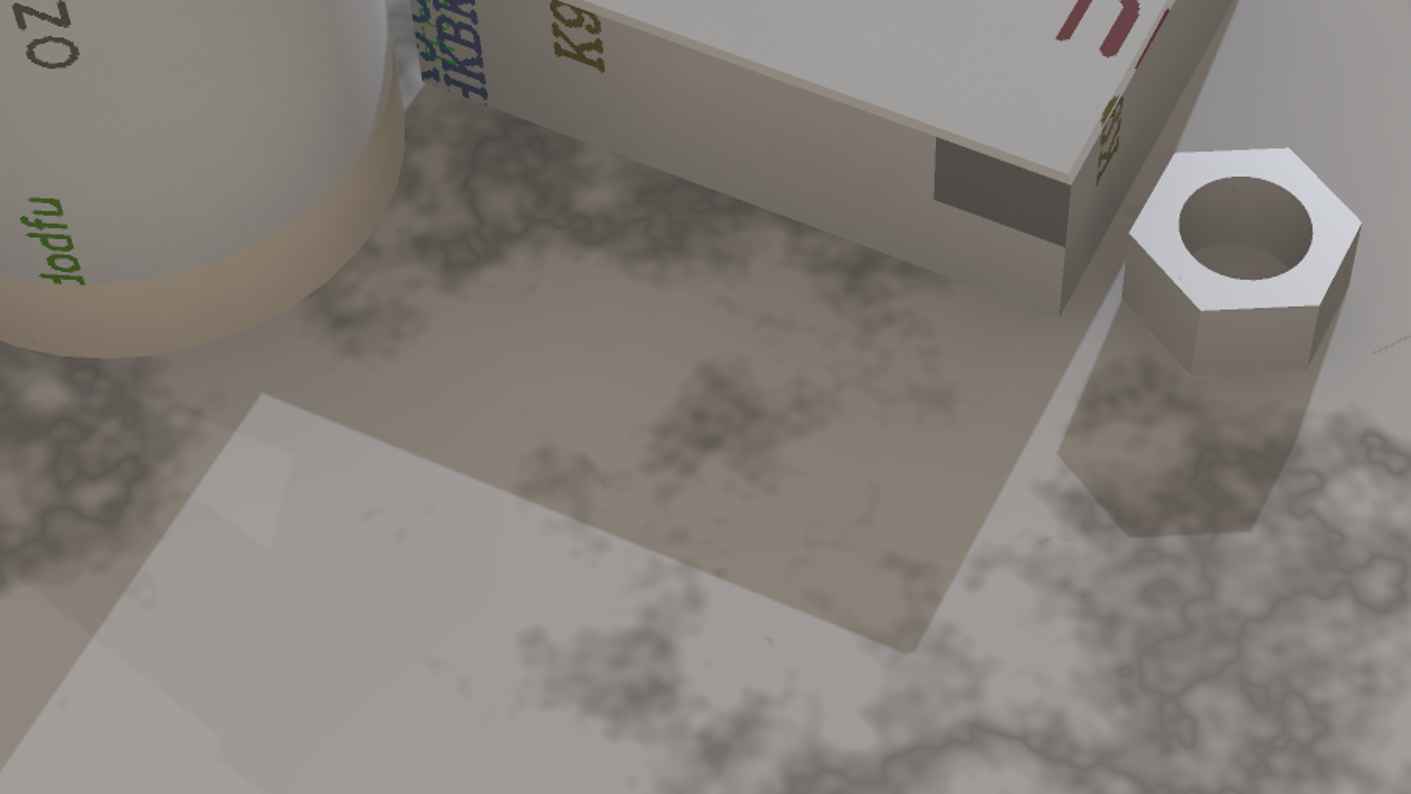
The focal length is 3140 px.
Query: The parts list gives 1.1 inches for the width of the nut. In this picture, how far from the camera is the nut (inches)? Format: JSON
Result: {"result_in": 15.7}
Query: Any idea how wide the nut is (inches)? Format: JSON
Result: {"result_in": 1.1}
